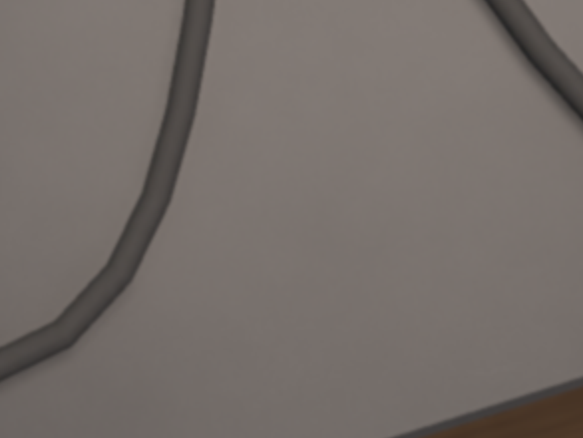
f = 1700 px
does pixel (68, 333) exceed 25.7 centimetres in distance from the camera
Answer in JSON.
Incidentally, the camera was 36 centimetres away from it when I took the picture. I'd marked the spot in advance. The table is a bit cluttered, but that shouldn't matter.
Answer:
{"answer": true}
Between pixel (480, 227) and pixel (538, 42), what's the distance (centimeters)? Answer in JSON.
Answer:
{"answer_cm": 4.2}
